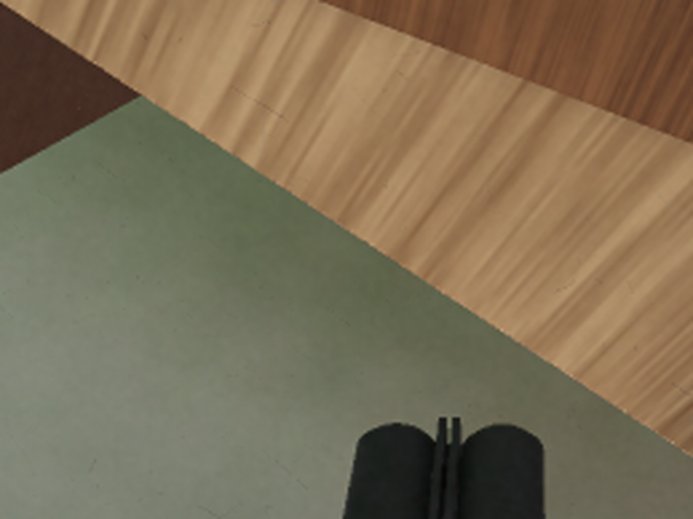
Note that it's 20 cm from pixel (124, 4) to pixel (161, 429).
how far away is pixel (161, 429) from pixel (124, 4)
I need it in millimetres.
It's 200 mm, as stated.
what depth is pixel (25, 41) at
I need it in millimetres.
1118 mm from the camera.
